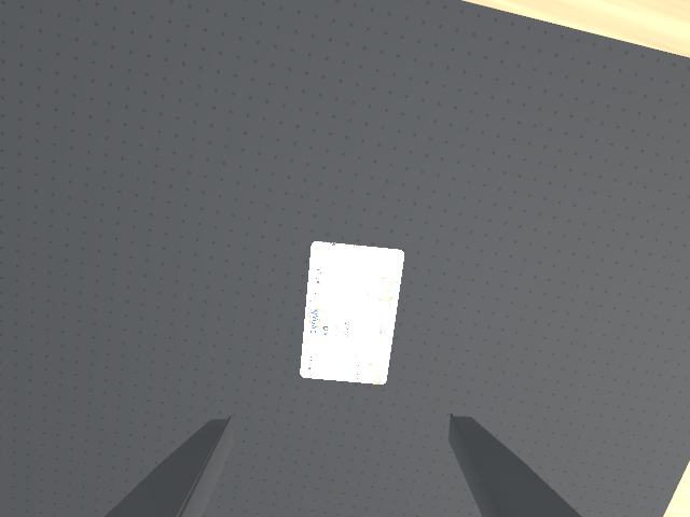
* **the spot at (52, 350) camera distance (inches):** 7.6
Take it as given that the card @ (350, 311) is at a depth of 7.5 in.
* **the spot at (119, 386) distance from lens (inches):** 7.8
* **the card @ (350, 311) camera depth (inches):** 7.5
